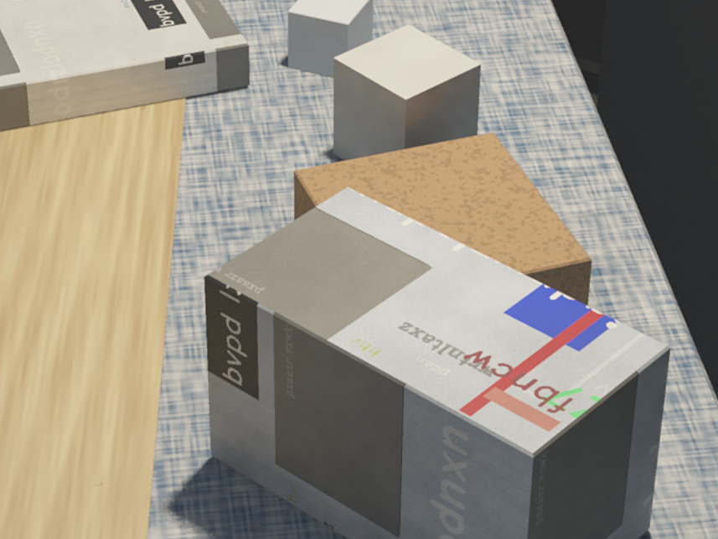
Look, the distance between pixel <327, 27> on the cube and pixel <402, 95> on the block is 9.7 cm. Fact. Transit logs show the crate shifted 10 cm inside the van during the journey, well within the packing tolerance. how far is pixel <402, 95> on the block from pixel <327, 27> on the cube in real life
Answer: 9.7 cm.
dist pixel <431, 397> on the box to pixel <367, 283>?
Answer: About 6.1 cm.
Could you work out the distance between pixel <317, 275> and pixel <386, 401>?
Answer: About 5.7 cm.
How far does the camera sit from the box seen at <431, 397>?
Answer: About 66.4 cm.
